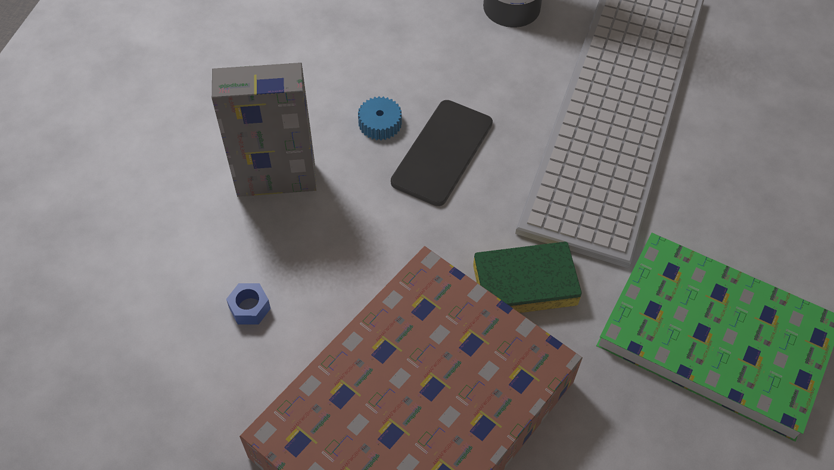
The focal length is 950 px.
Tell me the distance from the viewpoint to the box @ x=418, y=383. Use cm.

I'd estimate 90.5 centimeters.

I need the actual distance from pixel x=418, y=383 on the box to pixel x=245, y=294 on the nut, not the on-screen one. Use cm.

~22.6 centimeters

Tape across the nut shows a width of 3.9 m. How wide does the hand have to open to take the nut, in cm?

It looks closer to 3.9 centimeters, so I'd double-check that 3.9 m.

